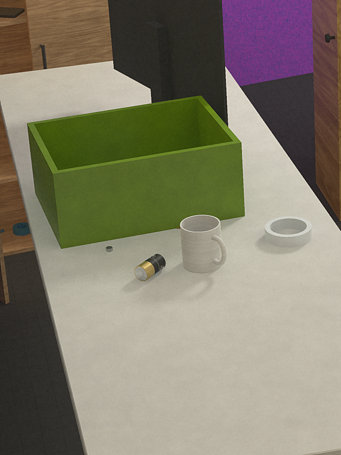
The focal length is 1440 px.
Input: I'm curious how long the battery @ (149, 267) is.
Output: Along its longest axis, the battery @ (149, 267) measures 7 cm.
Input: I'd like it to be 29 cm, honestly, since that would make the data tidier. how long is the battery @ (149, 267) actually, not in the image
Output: The true length of the battery @ (149, 267), not its pixel size, is 7 cm.
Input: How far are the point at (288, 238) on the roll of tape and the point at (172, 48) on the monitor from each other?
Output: A straight line from the point at (288, 238) on the roll of tape to the point at (172, 48) on the monitor would be 68 cm long.
